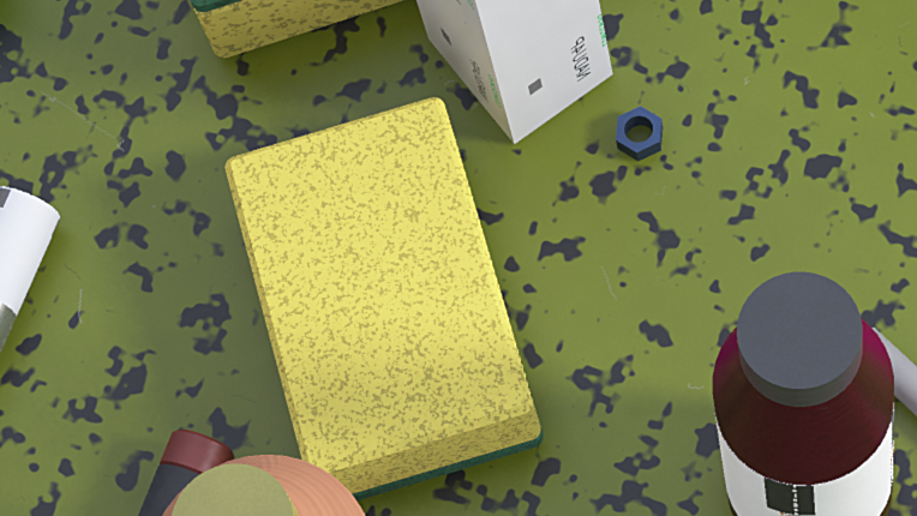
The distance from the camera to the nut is 883 mm.
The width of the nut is 13 mm.
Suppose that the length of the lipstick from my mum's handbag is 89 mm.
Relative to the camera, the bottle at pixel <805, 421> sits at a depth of 739 mm.
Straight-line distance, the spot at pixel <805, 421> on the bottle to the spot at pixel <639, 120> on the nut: 171 mm.
